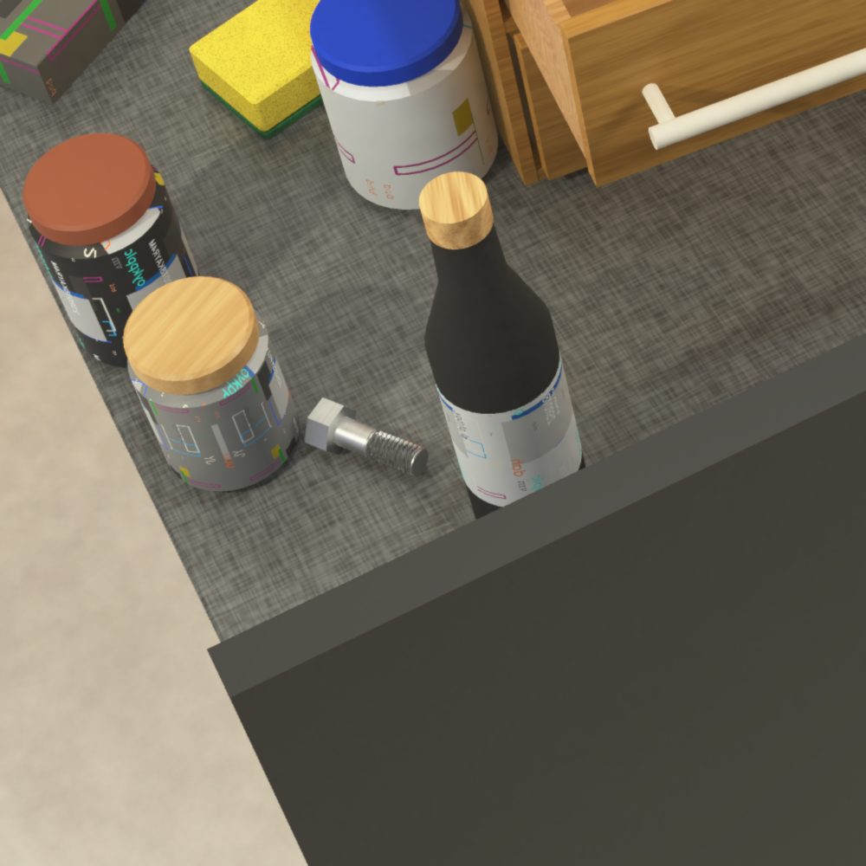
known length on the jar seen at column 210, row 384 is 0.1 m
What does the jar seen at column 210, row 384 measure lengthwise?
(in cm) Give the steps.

Real size = 10.0 cm (given)
Answer: 10.0 cm
